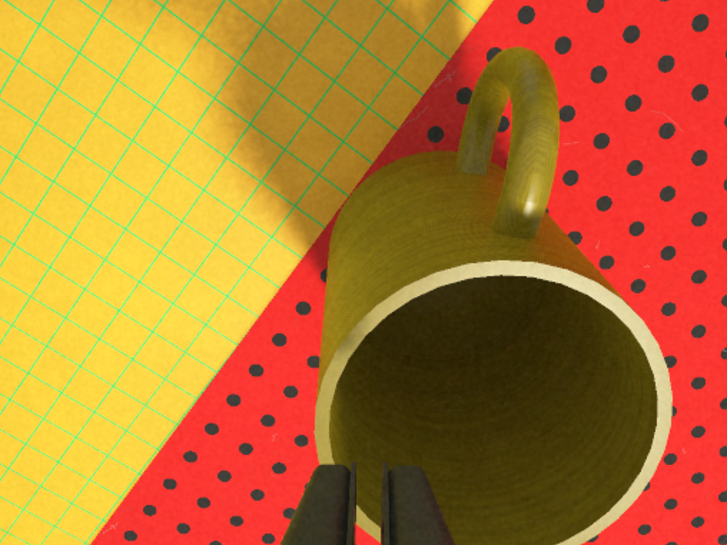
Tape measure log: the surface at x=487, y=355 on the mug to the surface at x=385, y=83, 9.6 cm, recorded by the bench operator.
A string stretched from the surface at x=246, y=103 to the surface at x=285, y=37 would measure 2.4 cm.
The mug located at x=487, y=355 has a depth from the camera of 25.2 cm.
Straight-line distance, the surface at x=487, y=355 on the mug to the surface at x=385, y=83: 9.6 cm.
